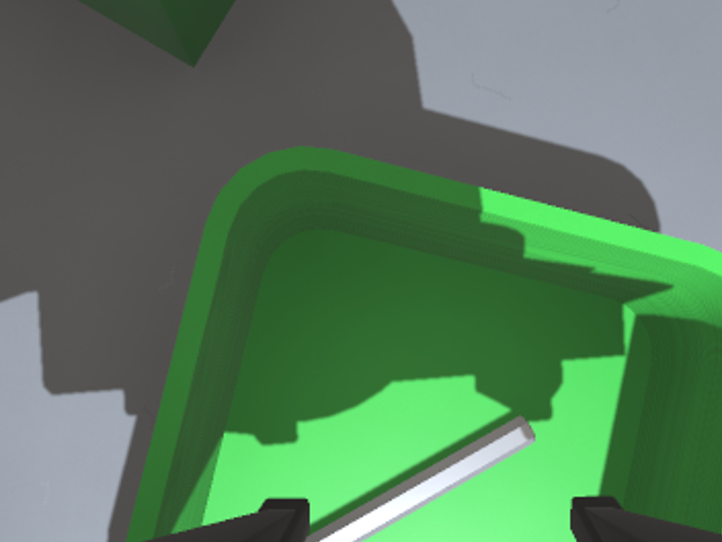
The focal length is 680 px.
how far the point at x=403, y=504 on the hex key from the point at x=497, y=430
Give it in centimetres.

Roughly 2.9 centimeters.

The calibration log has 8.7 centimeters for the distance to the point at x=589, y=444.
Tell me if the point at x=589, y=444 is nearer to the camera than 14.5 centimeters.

Yes.

